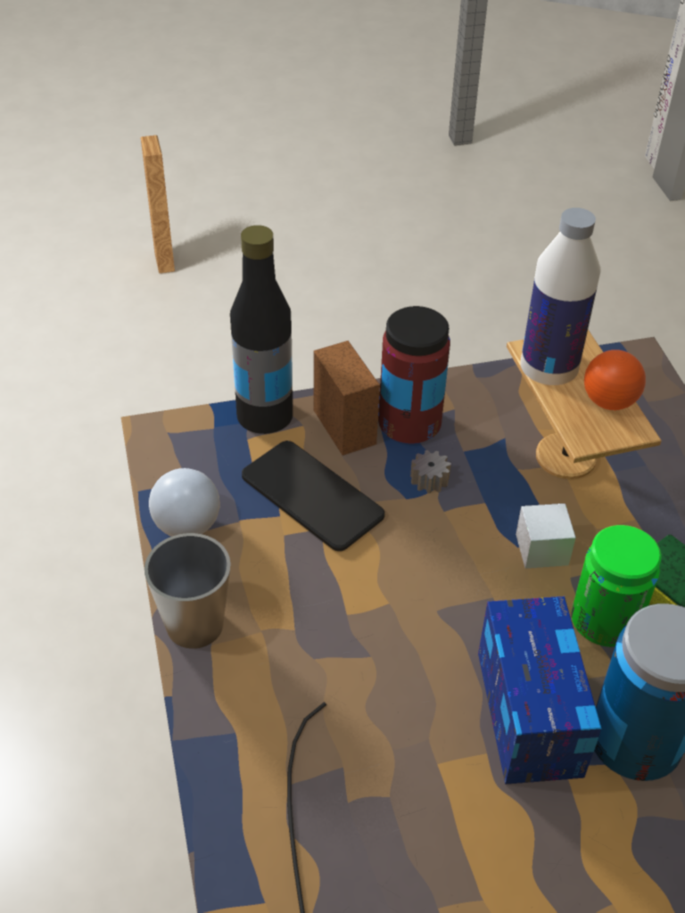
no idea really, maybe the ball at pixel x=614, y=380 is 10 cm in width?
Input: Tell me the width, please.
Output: 5.5 cm
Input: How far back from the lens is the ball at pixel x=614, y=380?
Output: 108 cm
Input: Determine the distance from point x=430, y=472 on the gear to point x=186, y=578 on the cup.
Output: 26.9 cm
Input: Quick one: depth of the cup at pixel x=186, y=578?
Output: 105.3 cm
